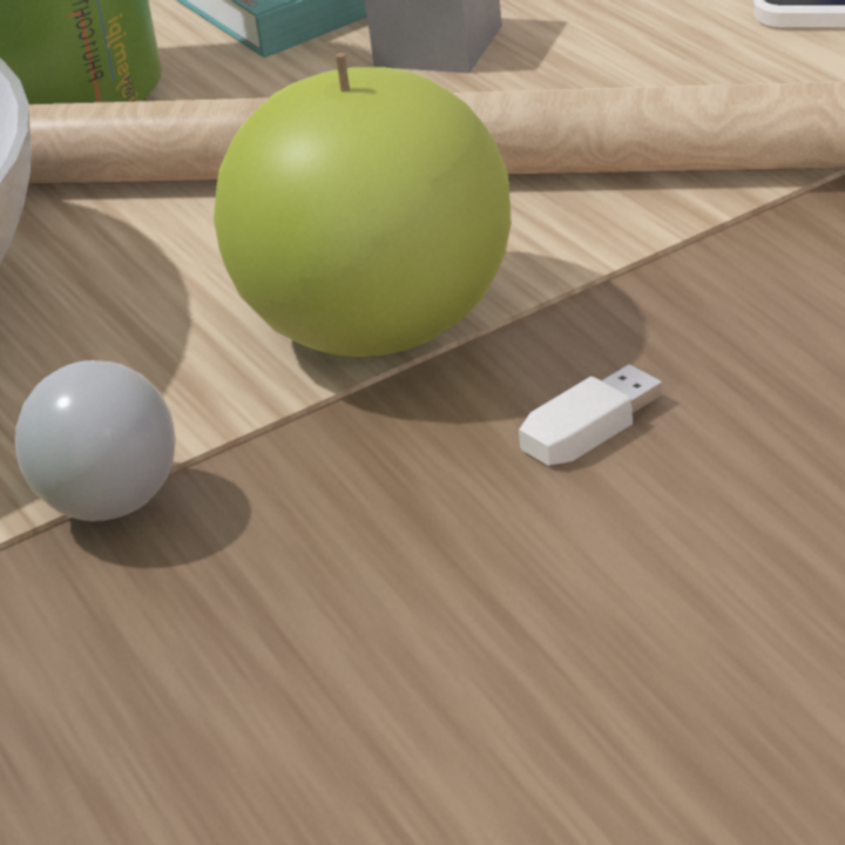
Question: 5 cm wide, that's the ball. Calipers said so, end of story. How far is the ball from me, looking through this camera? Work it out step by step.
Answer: Physical span ~ 5.0 cm (given)
Edge pixels: (15, 440), (175, 440)
Span in pixels = 175 - 15 = 160 px
Focal length ~ 2320 px
Depth = focal length * physical span / span in pixels = 2320 * 5.0 / 160 = 72.5 cm
